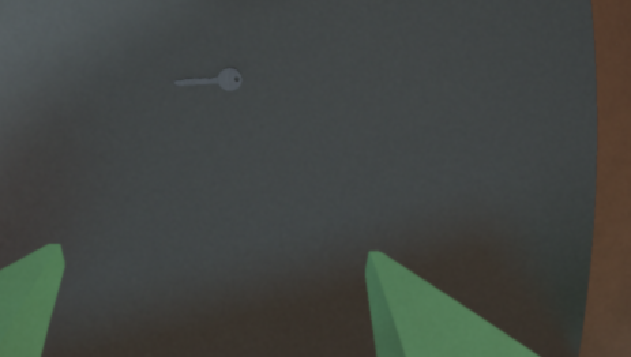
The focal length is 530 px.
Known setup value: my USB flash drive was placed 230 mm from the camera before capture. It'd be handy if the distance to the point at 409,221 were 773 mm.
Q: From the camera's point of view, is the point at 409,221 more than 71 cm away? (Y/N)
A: N
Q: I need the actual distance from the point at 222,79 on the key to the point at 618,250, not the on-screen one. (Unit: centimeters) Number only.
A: 157.1
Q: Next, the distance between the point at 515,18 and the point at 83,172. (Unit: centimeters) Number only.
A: 38
